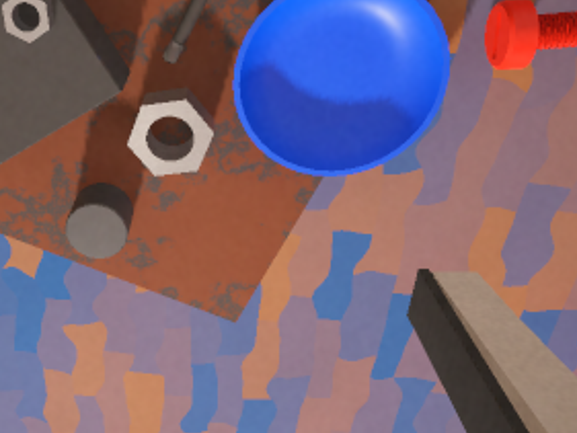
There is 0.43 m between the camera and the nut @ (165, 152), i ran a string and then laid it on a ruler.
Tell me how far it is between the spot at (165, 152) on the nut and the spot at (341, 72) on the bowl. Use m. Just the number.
0.127
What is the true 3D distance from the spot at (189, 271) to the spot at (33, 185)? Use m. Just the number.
0.139
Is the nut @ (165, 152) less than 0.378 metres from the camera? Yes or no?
No.
